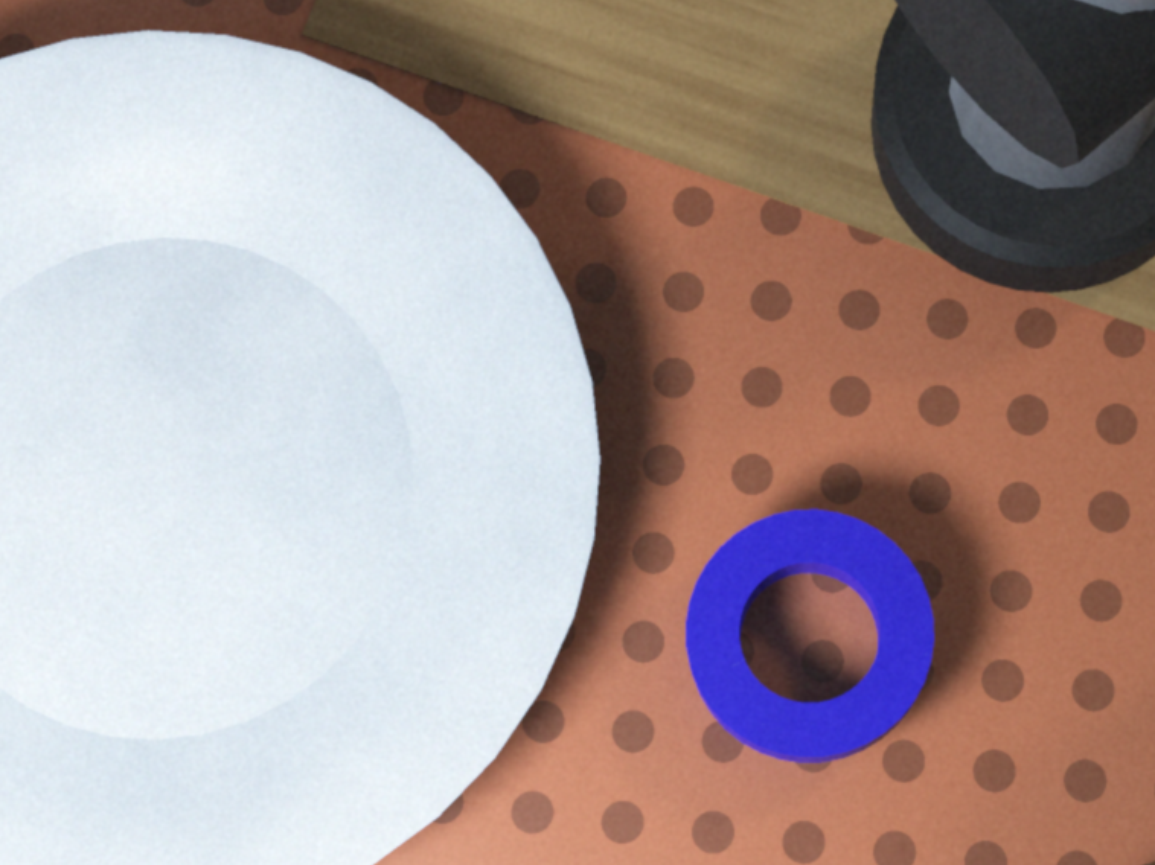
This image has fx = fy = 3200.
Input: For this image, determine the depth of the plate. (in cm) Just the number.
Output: 74.7
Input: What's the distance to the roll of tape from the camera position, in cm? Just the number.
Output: 72.5
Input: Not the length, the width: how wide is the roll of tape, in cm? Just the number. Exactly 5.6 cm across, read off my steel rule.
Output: 5.6
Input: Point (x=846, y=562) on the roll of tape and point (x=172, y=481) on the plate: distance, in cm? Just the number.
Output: 16
